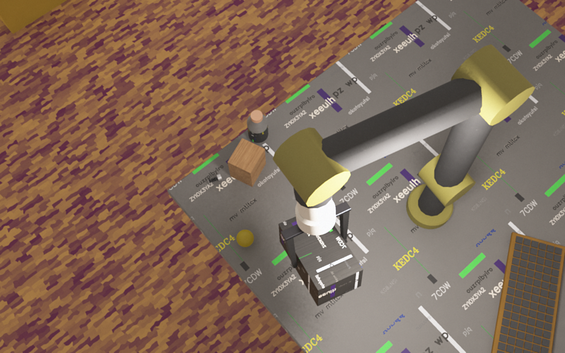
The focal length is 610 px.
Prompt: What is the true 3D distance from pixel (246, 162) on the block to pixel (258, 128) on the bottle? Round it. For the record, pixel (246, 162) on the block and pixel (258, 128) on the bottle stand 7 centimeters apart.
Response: 7 centimeters

